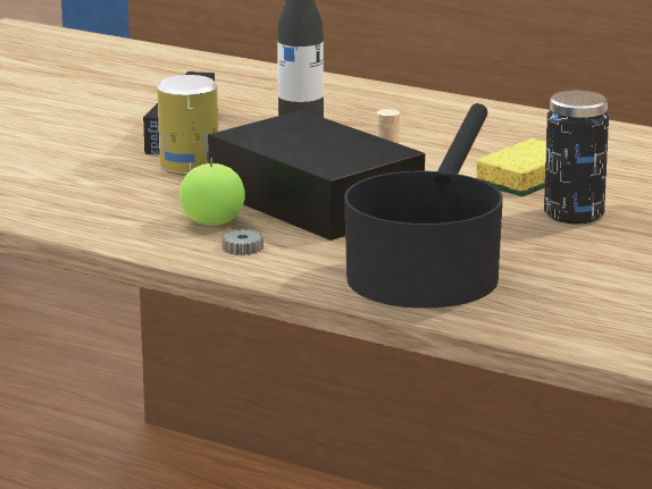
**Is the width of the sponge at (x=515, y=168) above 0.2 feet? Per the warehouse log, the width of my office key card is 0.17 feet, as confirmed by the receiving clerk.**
Yes.

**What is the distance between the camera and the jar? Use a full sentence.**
The camera is separated from the jar by 7.9 feet.

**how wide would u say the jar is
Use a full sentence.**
The width across the jar works out to 0.2 feet.

